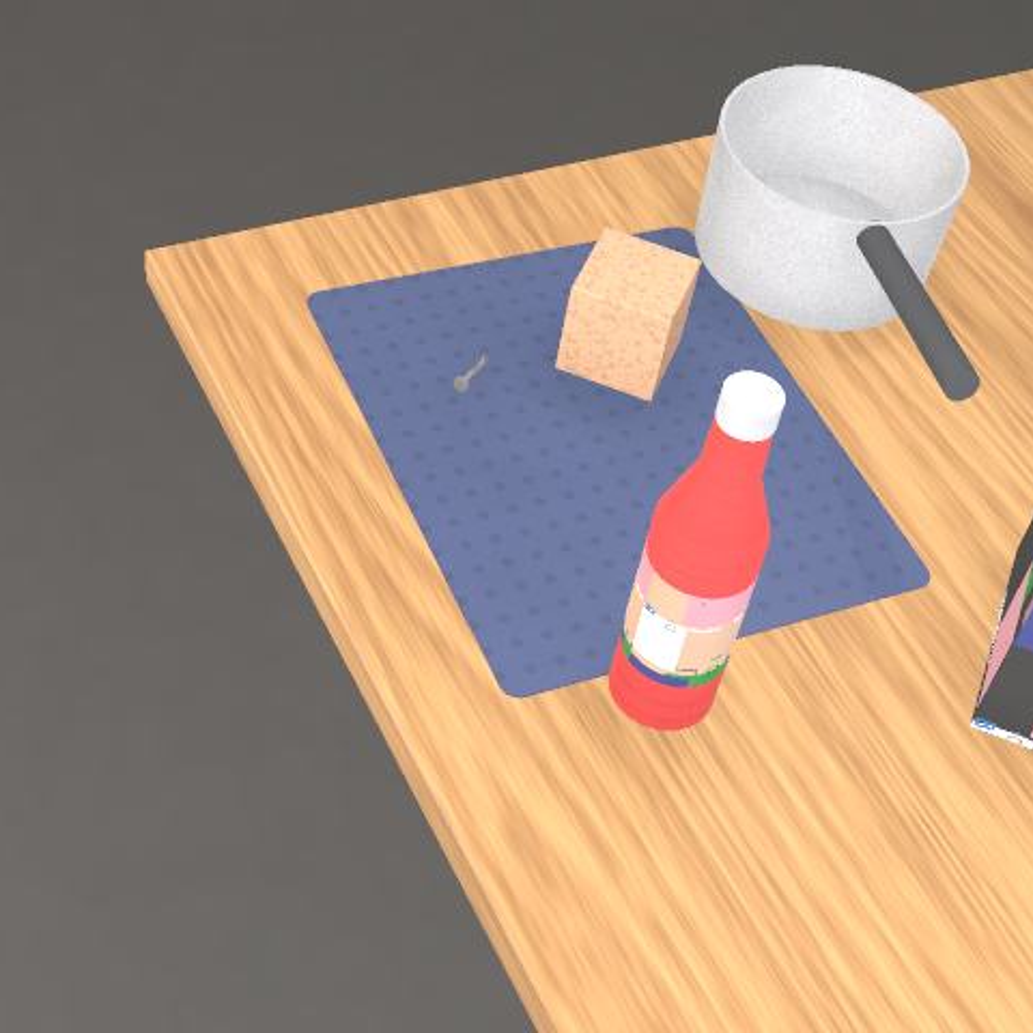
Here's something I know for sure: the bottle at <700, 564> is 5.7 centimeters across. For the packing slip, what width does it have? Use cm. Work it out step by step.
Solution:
Actual size ≈ 5.7 cm, as given
No estimate is needed, so the answer is 5.7 cm.
